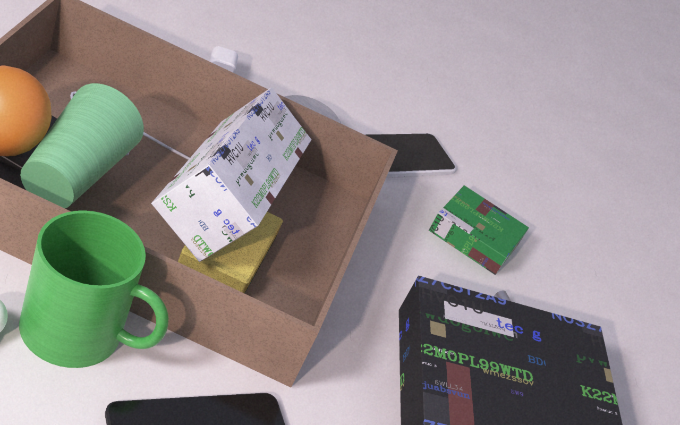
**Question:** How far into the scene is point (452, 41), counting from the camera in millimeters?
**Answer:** Around 1493 mm

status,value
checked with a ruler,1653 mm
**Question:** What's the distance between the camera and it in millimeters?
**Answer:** 1653 mm

